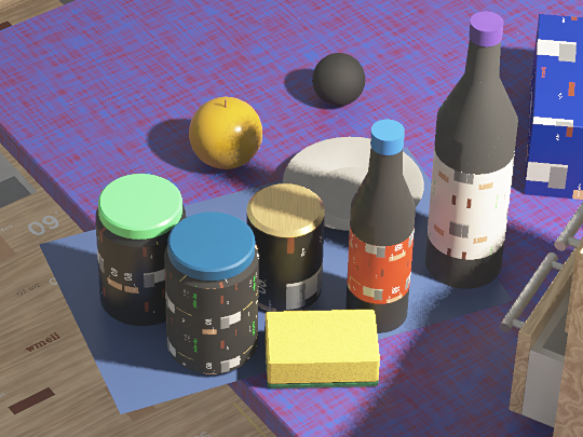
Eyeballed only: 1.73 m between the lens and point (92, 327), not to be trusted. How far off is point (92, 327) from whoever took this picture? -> ~2.14 m
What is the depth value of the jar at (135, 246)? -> ~2.06 m
